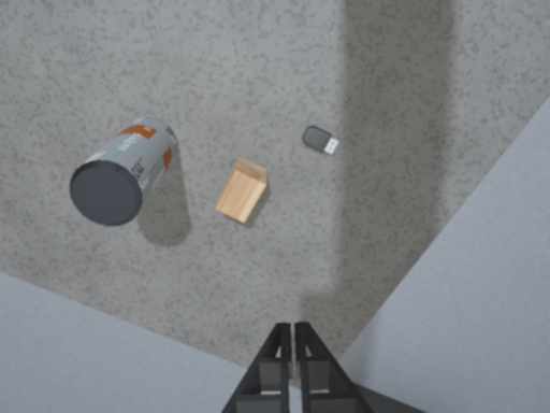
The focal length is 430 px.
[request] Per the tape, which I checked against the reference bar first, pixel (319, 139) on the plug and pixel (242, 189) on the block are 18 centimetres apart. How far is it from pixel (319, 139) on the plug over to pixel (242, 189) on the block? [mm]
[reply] 180 mm
